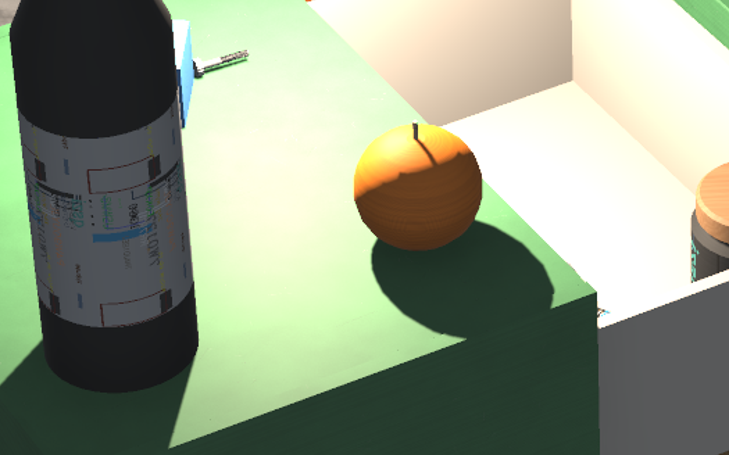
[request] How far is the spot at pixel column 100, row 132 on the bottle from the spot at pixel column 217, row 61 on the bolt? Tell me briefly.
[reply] It comes to 1ft.
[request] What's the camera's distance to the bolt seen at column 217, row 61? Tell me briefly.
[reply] Around 7.9ft.
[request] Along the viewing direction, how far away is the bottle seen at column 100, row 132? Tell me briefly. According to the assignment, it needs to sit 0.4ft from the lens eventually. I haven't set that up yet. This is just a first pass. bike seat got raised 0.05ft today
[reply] About 6.9ft from the camera.
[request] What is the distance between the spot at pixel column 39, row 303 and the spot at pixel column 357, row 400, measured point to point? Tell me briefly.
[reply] Somewhere around 0.5ft.
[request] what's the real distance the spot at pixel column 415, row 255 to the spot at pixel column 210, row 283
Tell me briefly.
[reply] roughly 0.3ft
